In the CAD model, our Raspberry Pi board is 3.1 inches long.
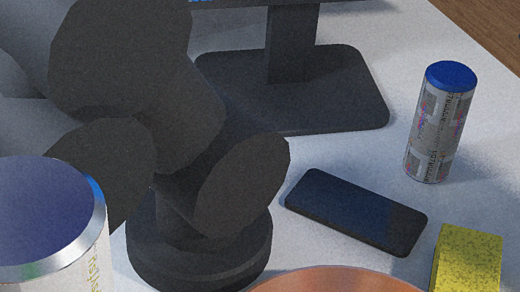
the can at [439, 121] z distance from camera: 32.7 inches
